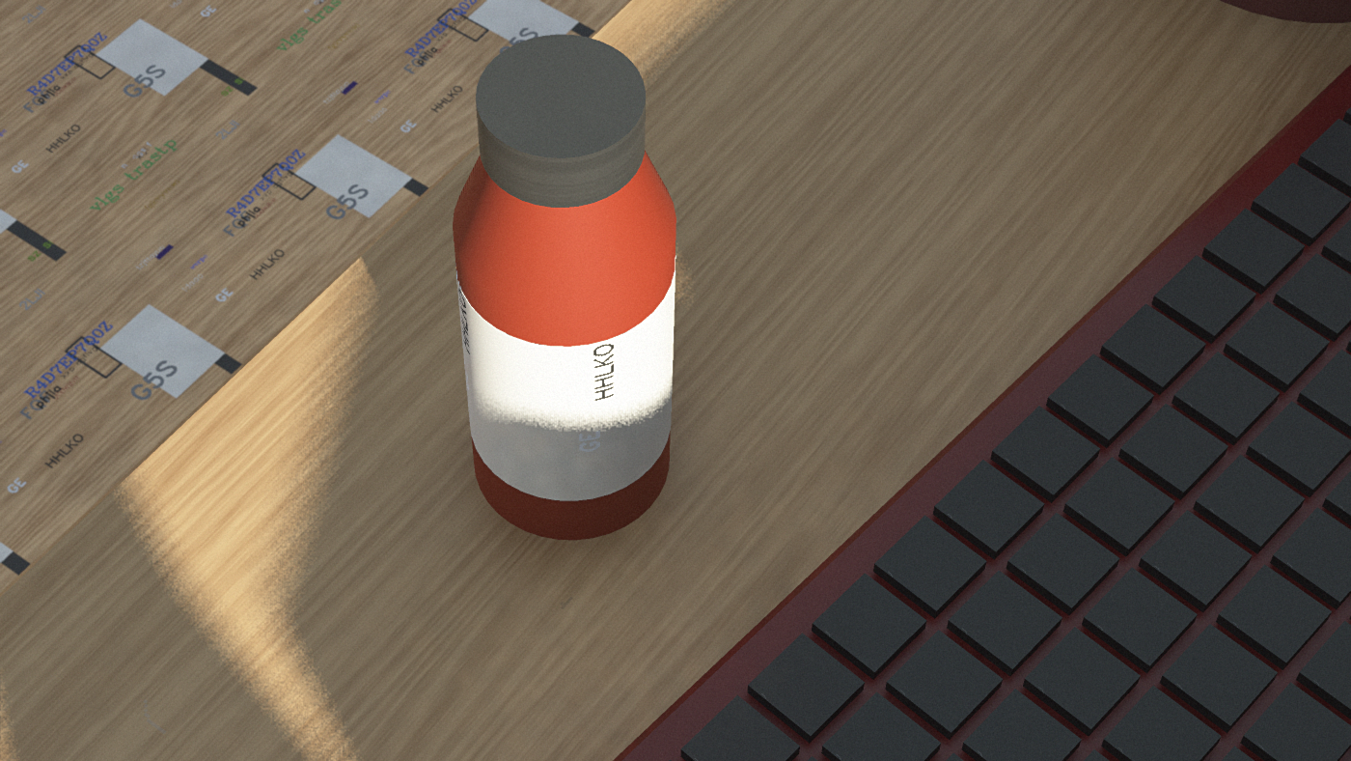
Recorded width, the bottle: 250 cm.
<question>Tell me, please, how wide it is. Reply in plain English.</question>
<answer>250 cm can't be right. It looks like about 4.1 cm.</answer>
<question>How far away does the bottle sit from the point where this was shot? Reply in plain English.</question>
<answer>Roughly 42.3 cm.</answer>
